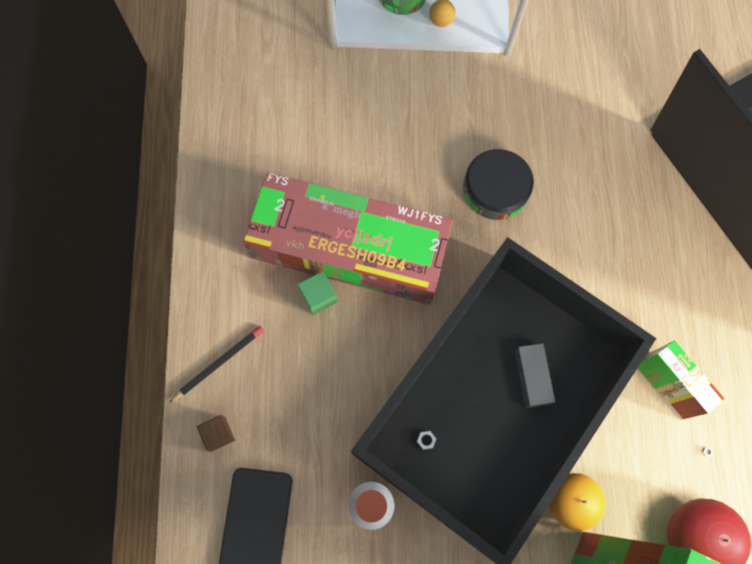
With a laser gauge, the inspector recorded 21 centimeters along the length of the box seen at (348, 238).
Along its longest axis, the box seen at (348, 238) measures 21 centimeters.
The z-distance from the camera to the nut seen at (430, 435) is 79 centimeters.
